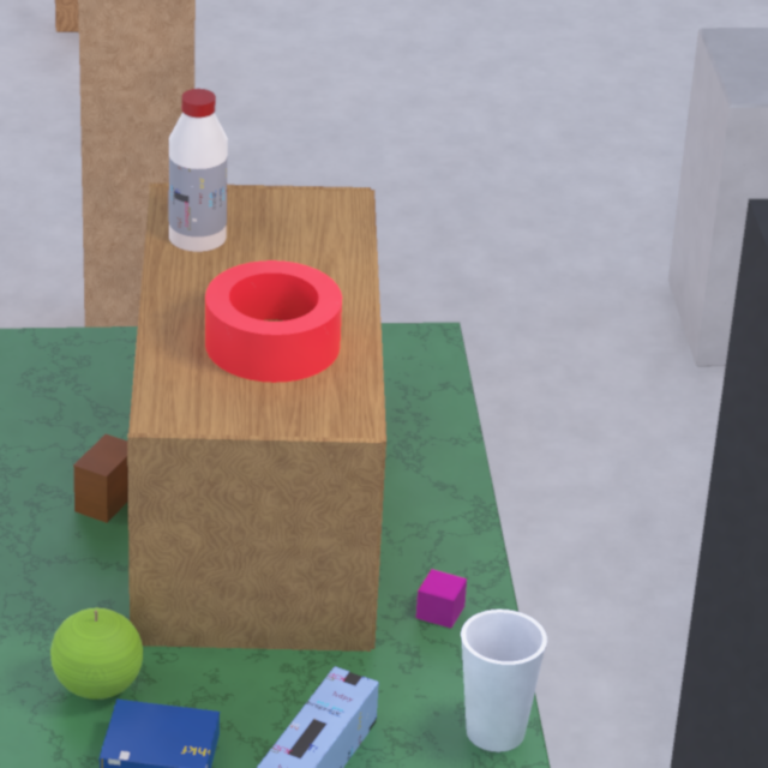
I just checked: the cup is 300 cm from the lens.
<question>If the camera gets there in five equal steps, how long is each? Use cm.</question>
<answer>60 cm</answer>
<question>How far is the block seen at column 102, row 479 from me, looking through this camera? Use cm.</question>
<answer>about 338 cm</answer>
